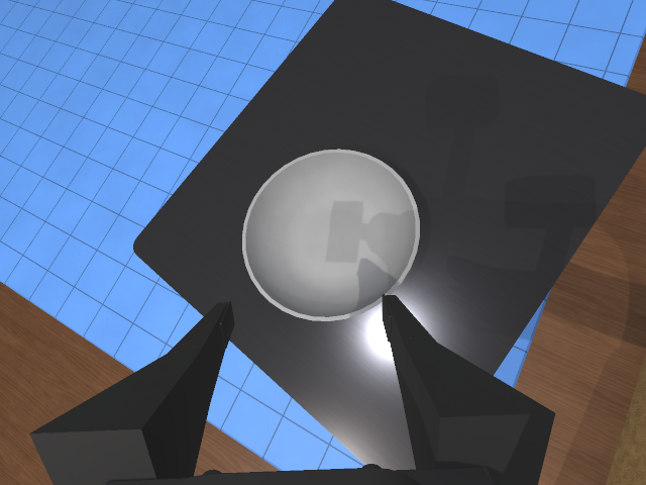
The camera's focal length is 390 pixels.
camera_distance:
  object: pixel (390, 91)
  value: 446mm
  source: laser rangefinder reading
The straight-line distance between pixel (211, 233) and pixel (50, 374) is 1319mm.
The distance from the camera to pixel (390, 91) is 446mm.
